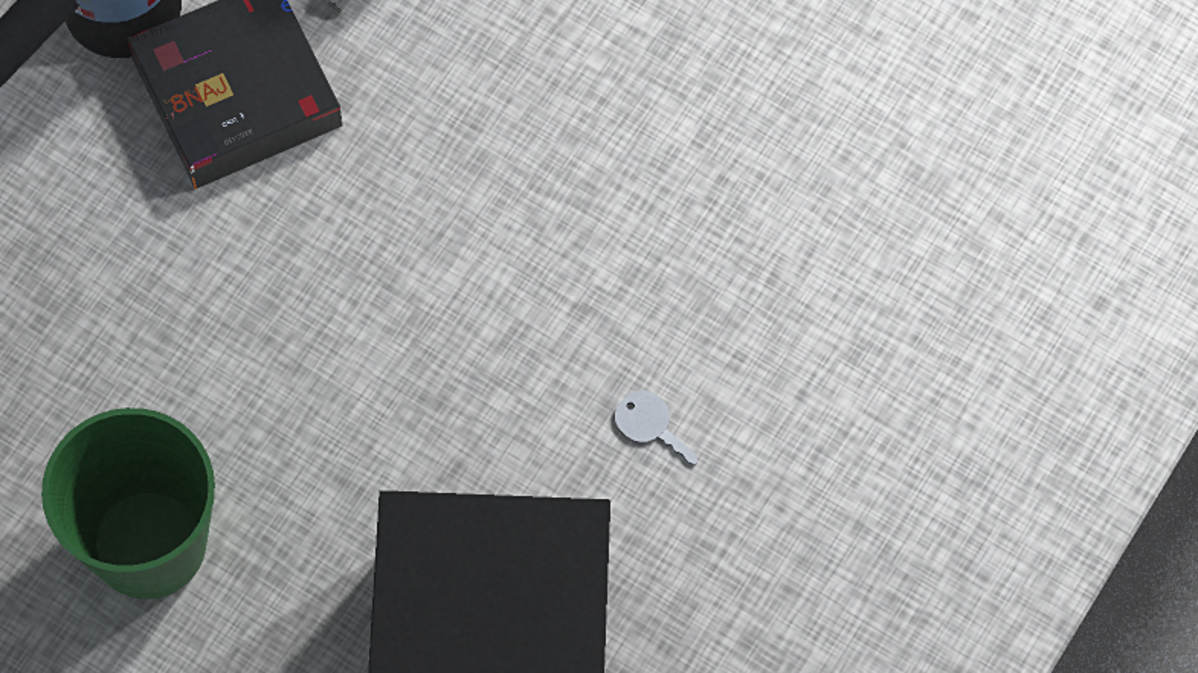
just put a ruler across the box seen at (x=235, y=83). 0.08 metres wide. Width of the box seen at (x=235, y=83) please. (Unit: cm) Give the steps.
True size = 8.0 cm, as given
Answer: 8.0 cm
